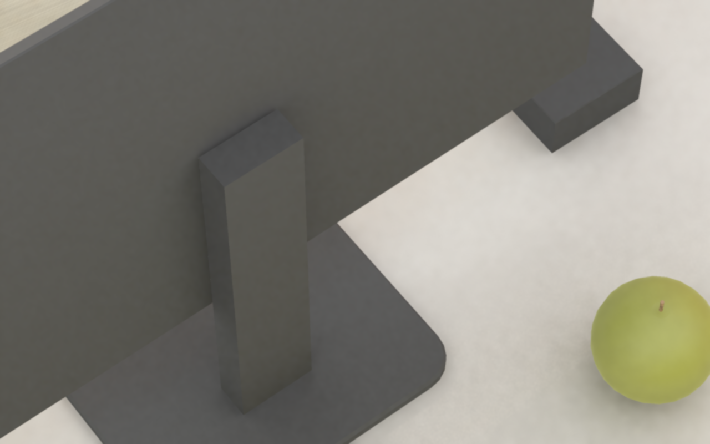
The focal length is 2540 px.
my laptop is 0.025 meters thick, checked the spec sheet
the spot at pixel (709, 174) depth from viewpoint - 1.8 meters.
